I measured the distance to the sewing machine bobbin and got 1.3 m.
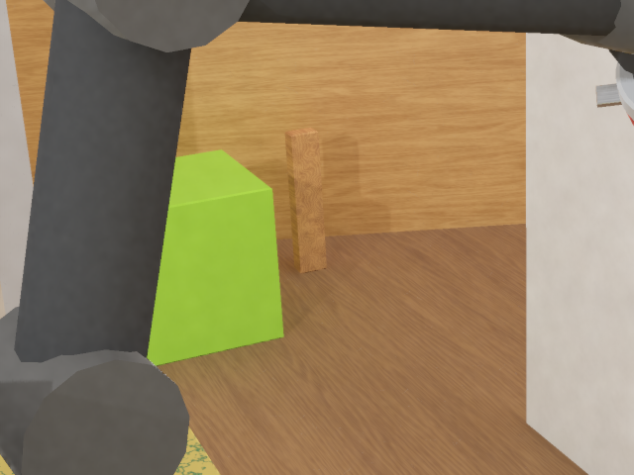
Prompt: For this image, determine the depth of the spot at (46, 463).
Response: around 0.691 m

